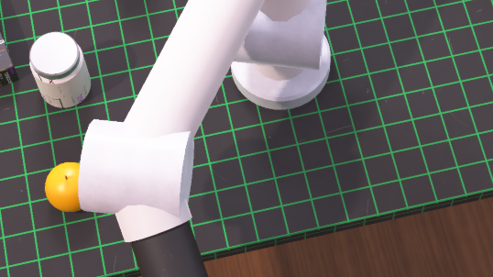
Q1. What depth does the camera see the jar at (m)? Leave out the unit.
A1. 1.59

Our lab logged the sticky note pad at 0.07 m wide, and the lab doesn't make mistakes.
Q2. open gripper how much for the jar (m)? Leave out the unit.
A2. 0.07

